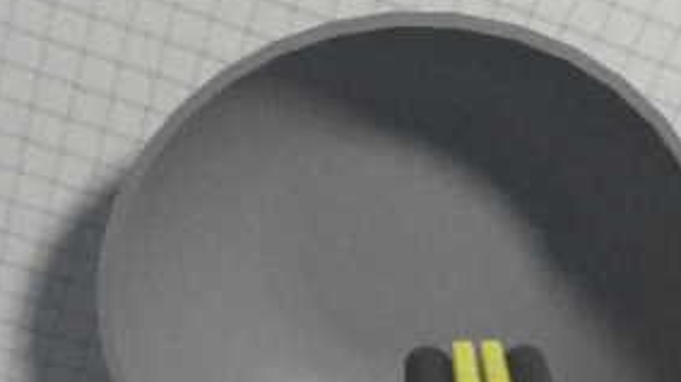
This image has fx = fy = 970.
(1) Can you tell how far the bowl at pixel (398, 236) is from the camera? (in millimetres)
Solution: 255 mm.
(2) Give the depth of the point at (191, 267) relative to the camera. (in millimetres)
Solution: The camera is 245 mm from the point at (191, 267).
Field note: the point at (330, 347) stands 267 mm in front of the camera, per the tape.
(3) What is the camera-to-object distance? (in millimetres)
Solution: It's 267 mm away.
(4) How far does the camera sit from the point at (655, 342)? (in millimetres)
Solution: It's 238 mm away.
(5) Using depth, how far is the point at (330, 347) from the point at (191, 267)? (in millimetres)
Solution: 47 mm
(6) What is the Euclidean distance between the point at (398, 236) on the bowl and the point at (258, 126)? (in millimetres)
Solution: It comes to 49 mm.
